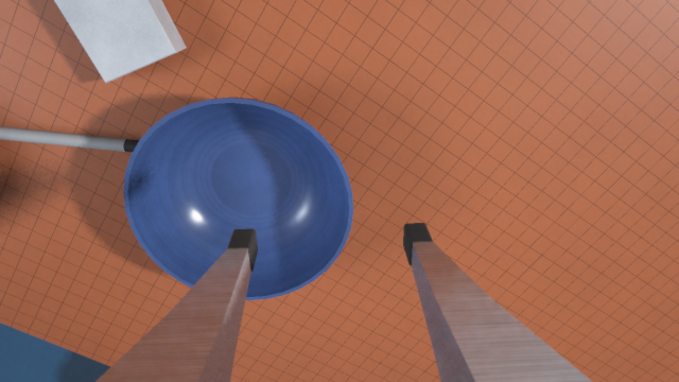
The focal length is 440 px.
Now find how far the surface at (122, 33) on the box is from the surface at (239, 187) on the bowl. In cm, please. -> 13.4
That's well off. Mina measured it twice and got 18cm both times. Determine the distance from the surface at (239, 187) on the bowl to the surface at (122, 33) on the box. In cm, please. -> 18
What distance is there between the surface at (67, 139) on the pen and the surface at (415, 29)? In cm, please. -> 35.6
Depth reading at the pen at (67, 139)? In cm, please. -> 43.9
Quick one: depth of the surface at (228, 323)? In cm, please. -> 17.4
